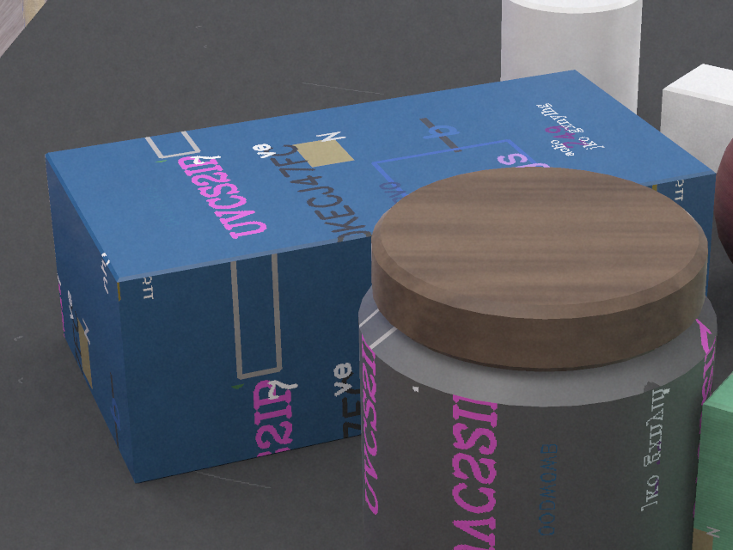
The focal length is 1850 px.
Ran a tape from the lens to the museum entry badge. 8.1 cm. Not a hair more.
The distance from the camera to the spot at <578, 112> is 54.1 cm.
